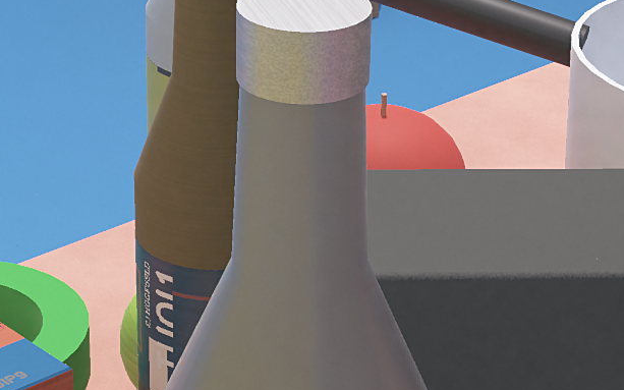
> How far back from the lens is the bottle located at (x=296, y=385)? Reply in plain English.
Its depth is about 492 mm.
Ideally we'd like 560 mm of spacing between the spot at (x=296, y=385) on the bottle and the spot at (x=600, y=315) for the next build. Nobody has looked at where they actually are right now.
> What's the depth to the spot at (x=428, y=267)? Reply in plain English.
Close to 653 mm.
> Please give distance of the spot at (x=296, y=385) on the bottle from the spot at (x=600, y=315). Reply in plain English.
Just about 163 mm.
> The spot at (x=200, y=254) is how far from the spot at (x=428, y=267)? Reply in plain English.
They're about 124 mm apart.
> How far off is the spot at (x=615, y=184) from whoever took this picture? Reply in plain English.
Maybe 707 mm.
